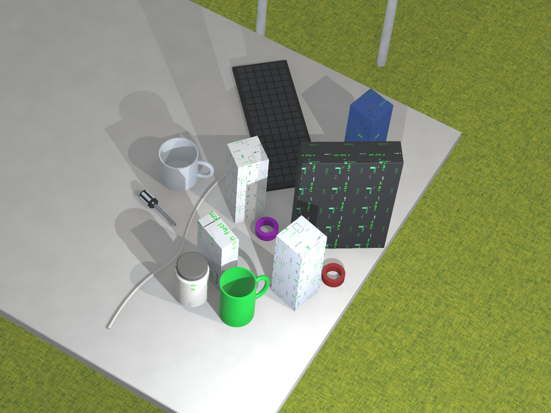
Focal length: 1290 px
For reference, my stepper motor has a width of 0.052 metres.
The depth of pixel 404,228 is 3.6 metres.
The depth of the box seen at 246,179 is 2.7 metres.
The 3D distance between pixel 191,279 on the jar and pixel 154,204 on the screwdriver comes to 0.3 metres.
